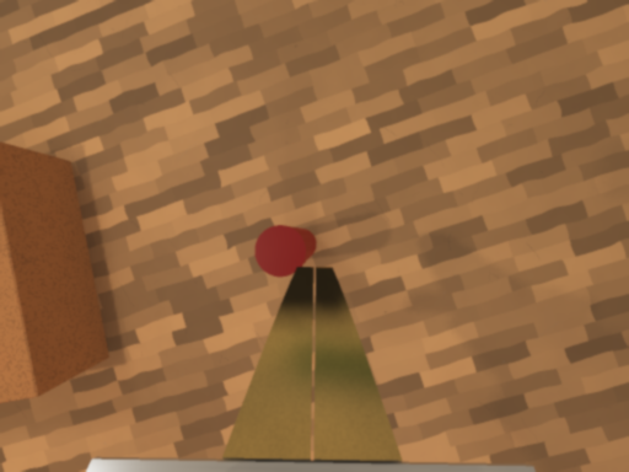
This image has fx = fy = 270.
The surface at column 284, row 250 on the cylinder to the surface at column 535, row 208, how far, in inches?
Approximately 8.2 inches
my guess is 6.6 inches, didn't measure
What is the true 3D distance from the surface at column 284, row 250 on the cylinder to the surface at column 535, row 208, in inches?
Approximately 8.2 inches
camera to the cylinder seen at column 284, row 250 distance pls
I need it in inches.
Approximately 5.4 inches
